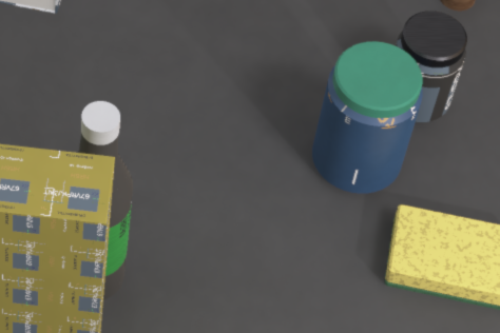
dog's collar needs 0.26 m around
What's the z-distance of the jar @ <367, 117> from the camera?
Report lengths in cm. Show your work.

Actual span ≈ 14.4 cm
Opposite edges: (349, 191), (386, 43)
Apparent span = √((386 − 349)² + (191 − 43)²) = 153 px
Focal length ≈ 1790 px
Distance from the camera = focal length × actual span ÷ apparent span = 1790 × 14.4 ÷ 153 = 168.5 cm
